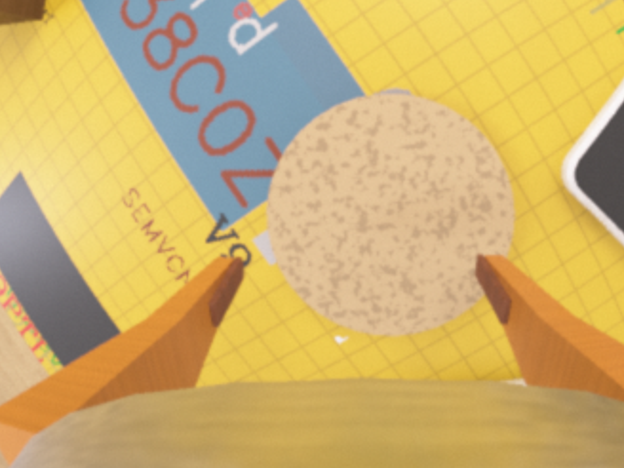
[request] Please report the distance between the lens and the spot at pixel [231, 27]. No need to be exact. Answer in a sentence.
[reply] It's about 15 cm away.
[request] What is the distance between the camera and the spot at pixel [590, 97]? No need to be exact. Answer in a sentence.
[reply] It's roughly 13 cm from the lens.
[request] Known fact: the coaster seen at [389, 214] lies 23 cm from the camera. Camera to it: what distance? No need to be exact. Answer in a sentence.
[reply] That's given as 23 cm.
